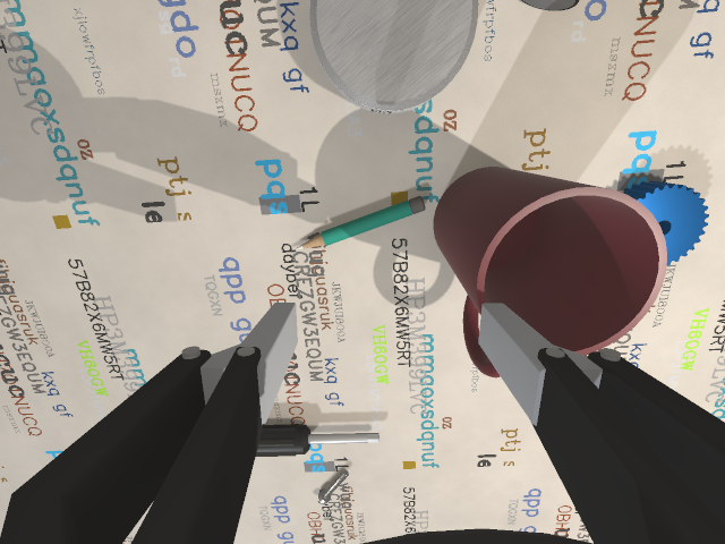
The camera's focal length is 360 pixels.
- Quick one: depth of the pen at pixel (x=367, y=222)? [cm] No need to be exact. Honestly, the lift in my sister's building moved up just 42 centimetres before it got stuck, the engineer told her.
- Approx. 24 centimetres.
